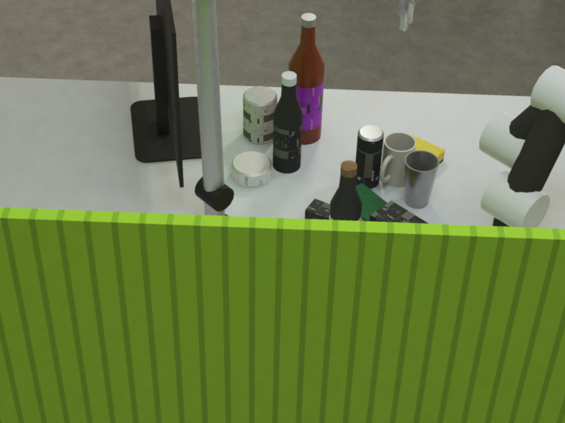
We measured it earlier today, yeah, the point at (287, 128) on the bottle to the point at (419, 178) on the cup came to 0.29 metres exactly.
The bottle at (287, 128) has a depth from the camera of 2.28 metres.
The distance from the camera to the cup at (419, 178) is 2.21 metres.
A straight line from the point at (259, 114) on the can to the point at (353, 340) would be 0.96 metres long.
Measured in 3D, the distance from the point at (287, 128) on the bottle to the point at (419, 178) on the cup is 0.29 metres.
